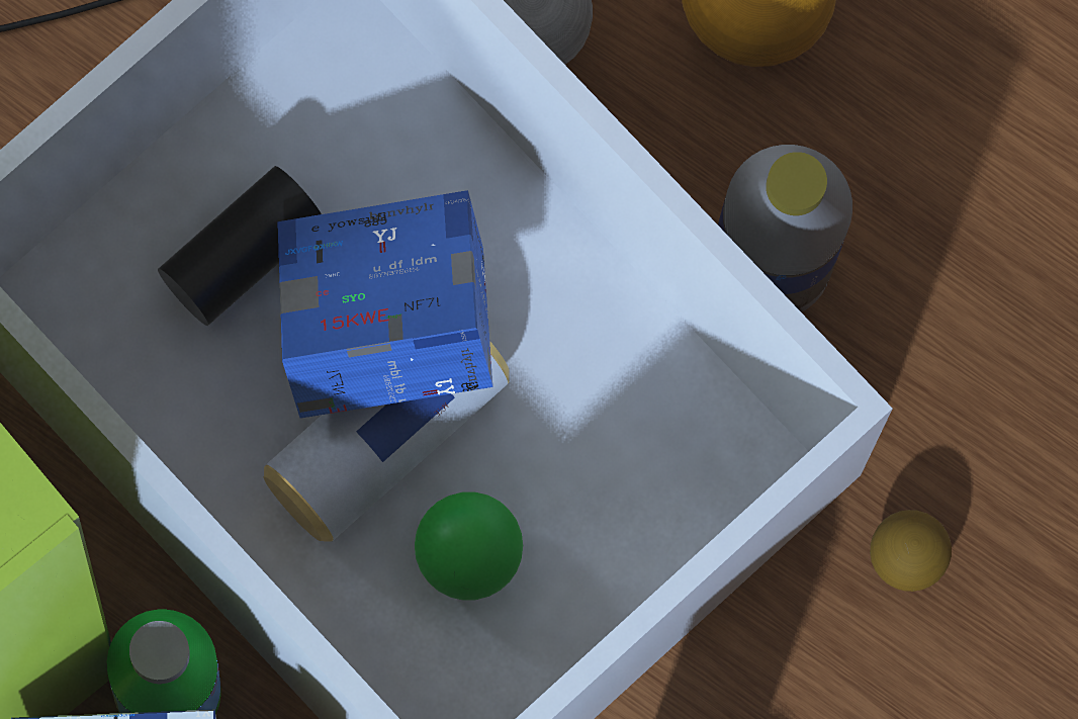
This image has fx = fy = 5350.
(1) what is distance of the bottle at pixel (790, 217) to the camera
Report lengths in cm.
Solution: Approximately 272cm.
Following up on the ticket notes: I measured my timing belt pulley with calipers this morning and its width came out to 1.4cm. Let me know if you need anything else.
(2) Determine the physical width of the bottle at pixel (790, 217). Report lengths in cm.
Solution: Approximately 6cm.
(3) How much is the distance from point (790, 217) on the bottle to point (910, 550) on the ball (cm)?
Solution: Approximately 20cm.
